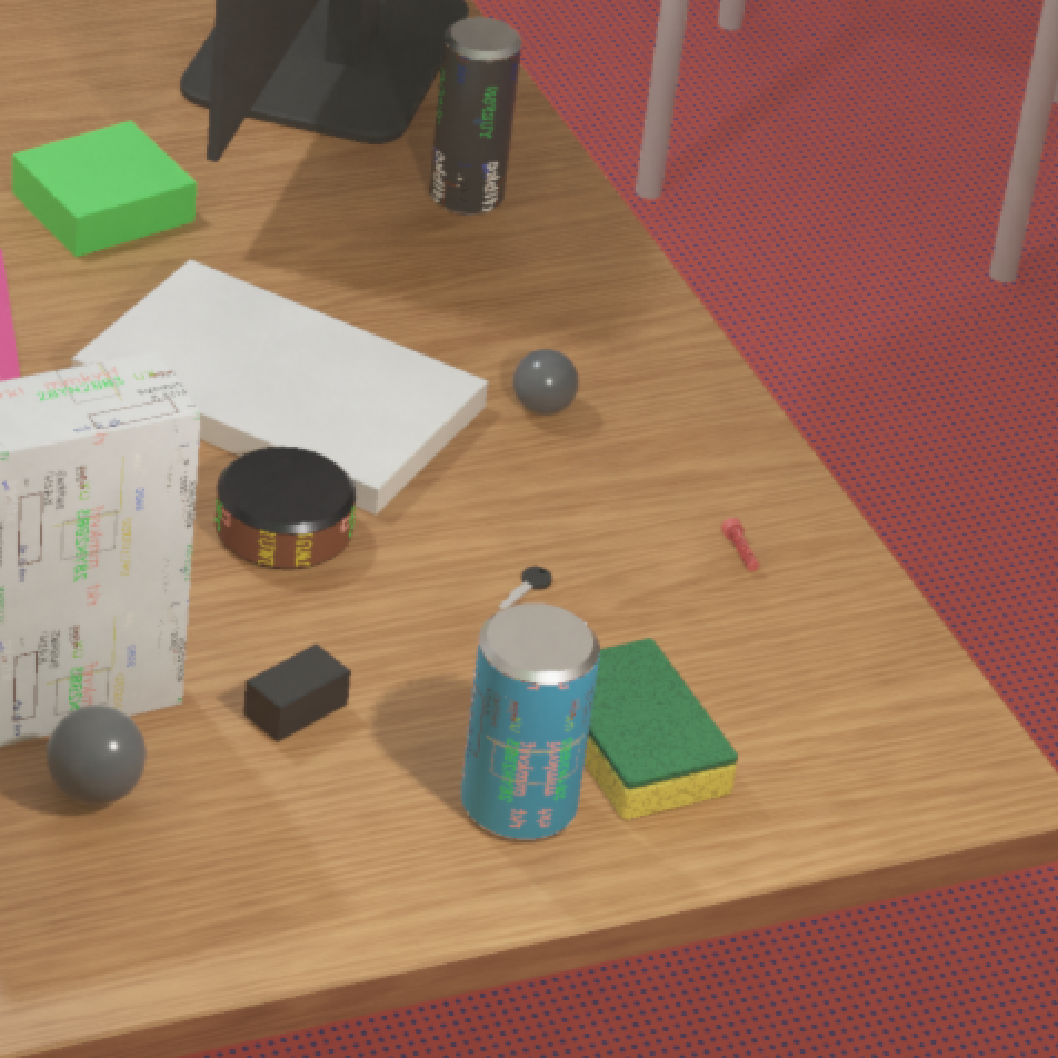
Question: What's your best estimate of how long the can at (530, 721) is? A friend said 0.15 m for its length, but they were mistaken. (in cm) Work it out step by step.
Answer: Distance from the camera: about 205.0 cm
Endpoints: (516, 839), (544, 605)
Span in the image = sqrt((544 - 516)^2 + (839 - 605)^2) = 236 px
Focal length: about 3730 px
True span = distance from the camera * span in the image / focal length = 205.0 * 236 / 3730 = 13.0 cm
